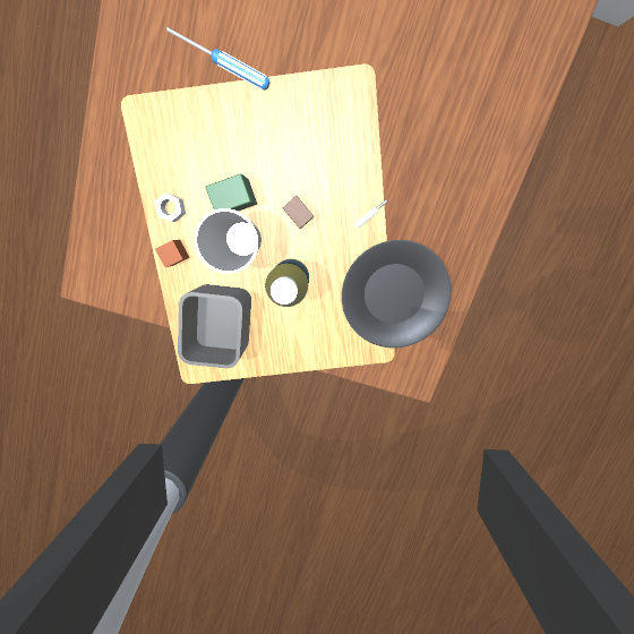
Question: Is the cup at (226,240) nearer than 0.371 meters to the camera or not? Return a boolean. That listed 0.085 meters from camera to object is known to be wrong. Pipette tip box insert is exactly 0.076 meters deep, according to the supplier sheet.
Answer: False

